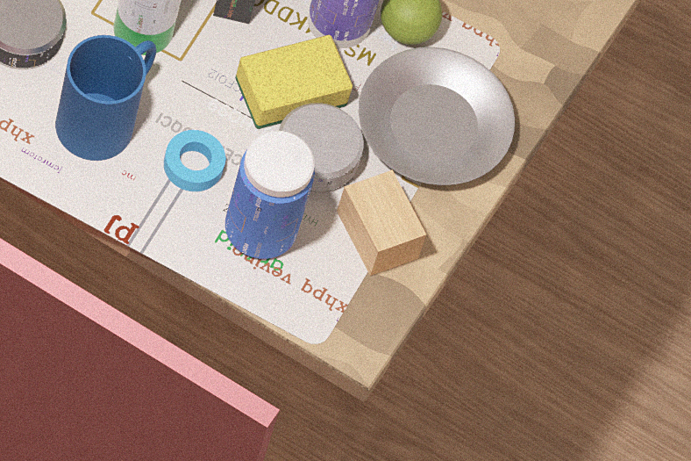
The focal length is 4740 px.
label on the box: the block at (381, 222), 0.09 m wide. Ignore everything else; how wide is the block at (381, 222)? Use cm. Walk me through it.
Real size ≈ 9.0 cm (given)
So the width is 9.0 cm.
